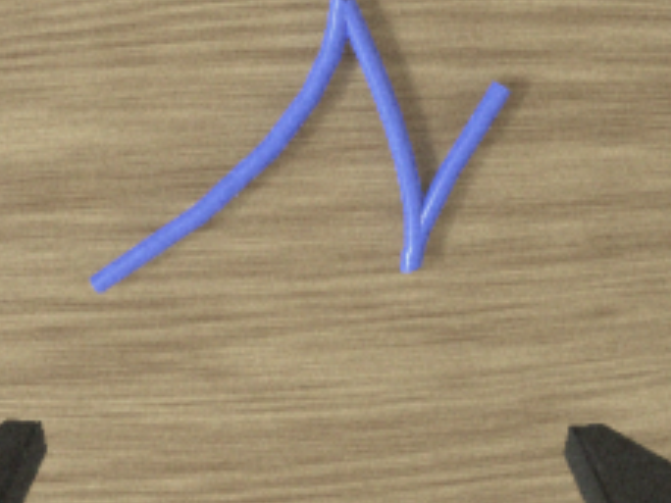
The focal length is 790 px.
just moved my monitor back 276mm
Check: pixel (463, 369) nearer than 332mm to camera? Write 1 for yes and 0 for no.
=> 1
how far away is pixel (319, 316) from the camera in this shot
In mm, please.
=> 235mm
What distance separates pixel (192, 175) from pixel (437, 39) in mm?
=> 76mm
